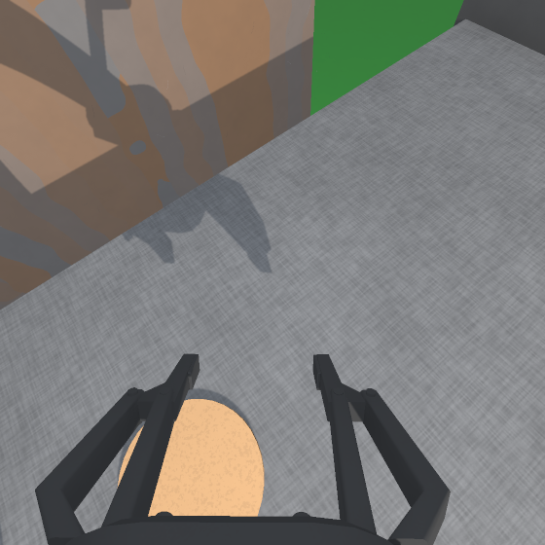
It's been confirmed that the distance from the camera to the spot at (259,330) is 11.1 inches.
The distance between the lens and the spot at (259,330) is 11.1 inches.
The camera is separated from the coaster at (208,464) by 9.3 inches.
